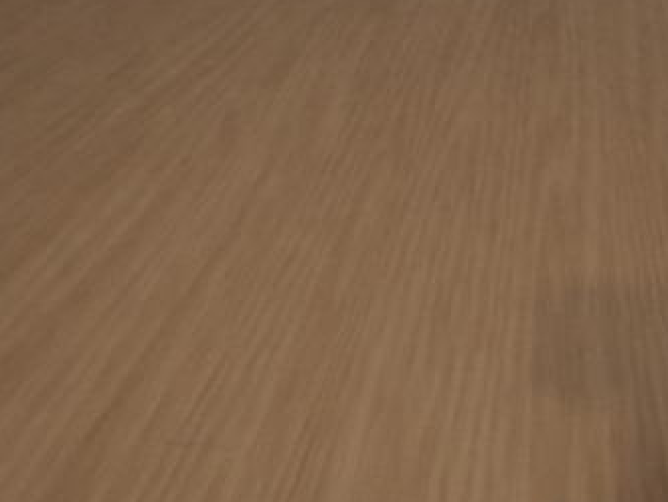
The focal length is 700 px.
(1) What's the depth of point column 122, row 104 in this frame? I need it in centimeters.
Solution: About 45.8 cm.
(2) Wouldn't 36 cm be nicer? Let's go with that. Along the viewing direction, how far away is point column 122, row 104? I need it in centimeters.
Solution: About 45.8 cm.
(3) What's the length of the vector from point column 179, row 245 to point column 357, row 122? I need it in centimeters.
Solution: About 14.4 cm.
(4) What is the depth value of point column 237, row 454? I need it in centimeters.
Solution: About 22.7 cm.
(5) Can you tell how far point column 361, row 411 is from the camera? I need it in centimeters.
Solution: About 23.8 cm.
